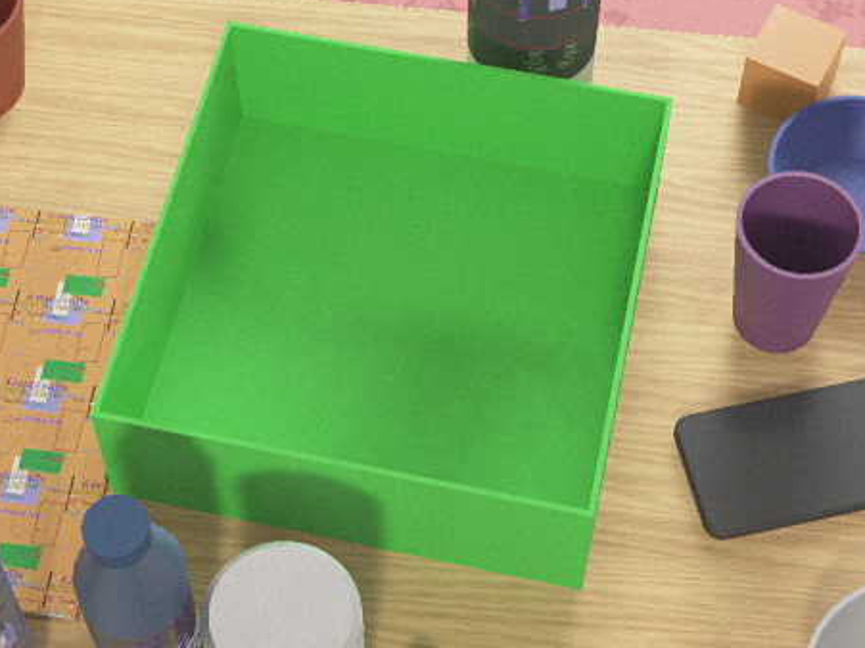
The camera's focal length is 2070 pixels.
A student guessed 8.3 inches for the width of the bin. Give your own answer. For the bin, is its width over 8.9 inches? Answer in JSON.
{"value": true}
